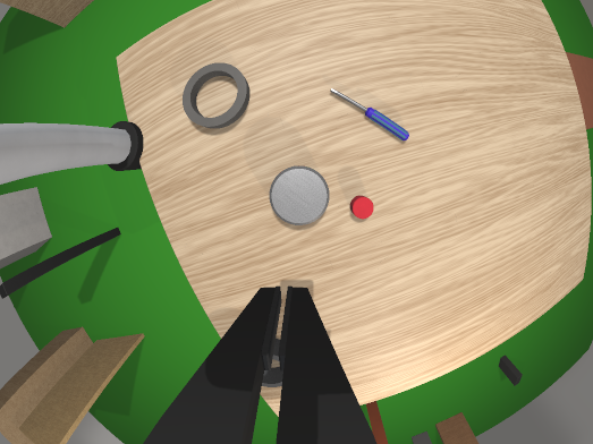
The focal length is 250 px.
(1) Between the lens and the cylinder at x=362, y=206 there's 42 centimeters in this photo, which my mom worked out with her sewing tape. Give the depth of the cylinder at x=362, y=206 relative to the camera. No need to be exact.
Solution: 42 centimeters, going by the figure you gave.
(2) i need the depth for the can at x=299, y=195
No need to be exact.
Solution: 40 centimeters from the camera.
